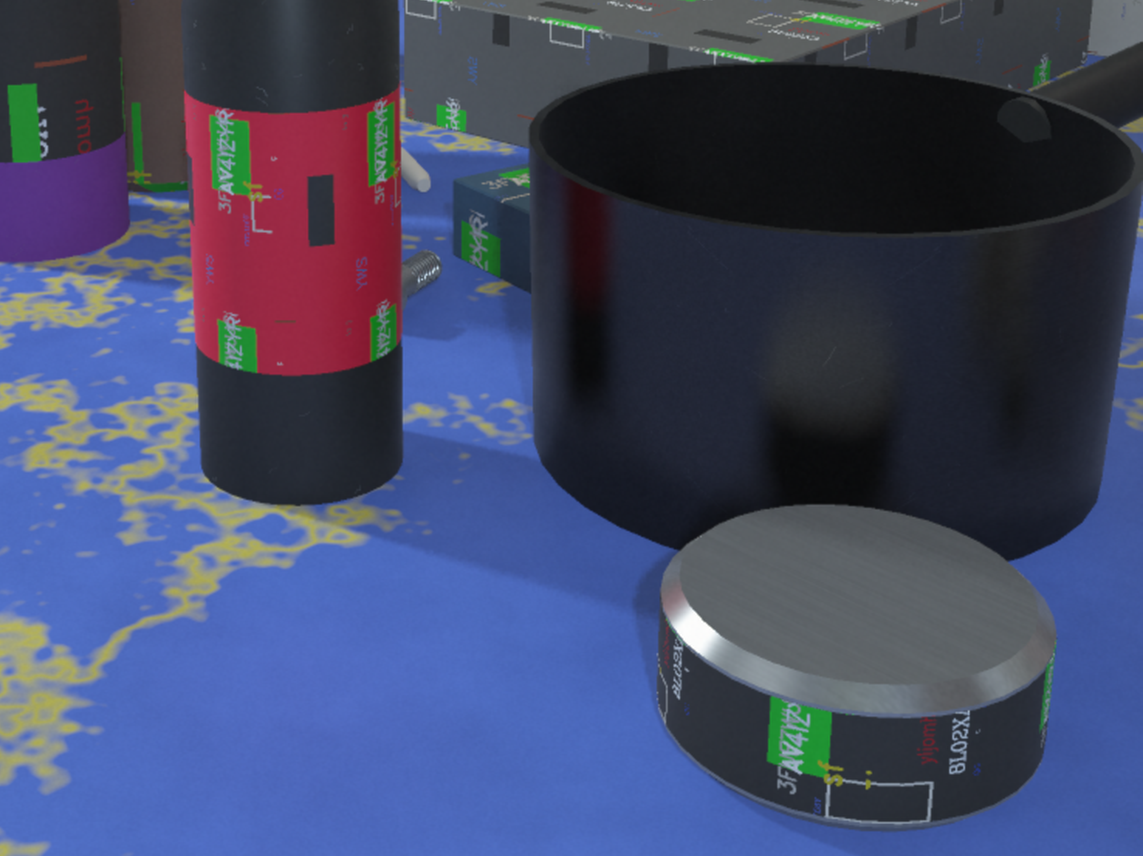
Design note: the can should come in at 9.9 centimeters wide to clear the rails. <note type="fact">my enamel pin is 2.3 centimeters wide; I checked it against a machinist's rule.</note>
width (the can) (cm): 8.1
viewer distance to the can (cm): 39
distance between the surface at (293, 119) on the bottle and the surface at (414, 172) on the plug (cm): 30
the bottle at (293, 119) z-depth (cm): 50
